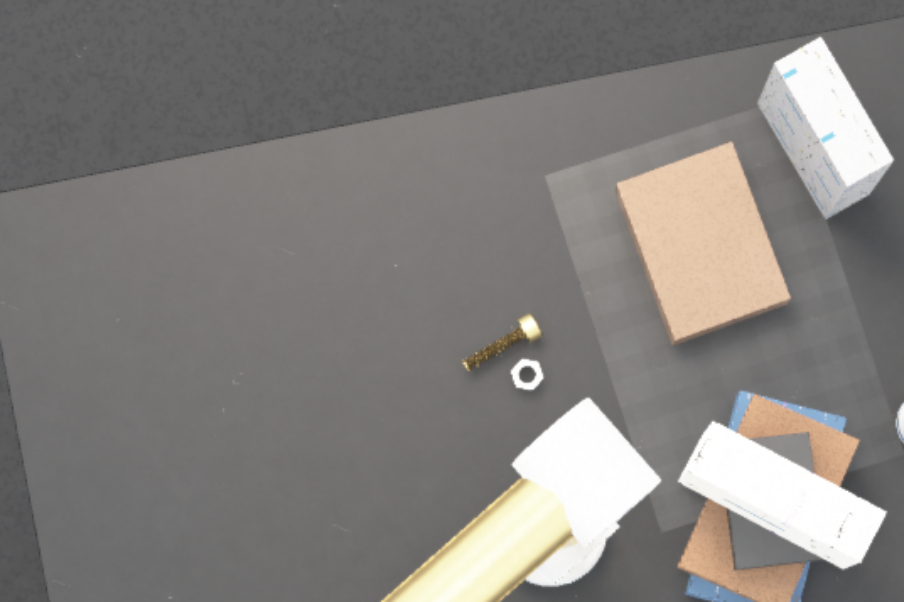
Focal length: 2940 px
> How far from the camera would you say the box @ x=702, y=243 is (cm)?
About 330cm
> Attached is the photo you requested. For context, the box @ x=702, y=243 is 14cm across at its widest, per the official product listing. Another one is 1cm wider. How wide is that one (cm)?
15cm
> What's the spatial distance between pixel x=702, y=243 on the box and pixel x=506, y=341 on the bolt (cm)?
About 24cm
